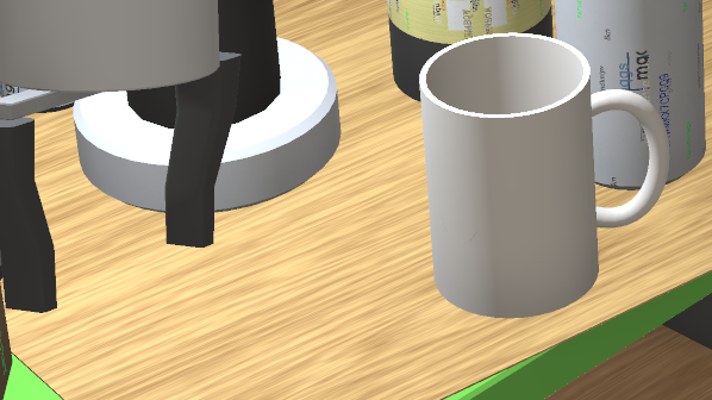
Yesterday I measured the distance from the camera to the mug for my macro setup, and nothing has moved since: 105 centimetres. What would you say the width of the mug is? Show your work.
Depth = 105.0 cm (given)
Edge pixels: (428, 181), (669, 163)
Size in pixels = √((669 − 428)² + (181 − 163)²) = 242 px
Focal length ≈ 3030 px
Physical size = depth × size in pixels ÷ focal length = 105.0 × 242 ÷ 3030 = 8.4 cm
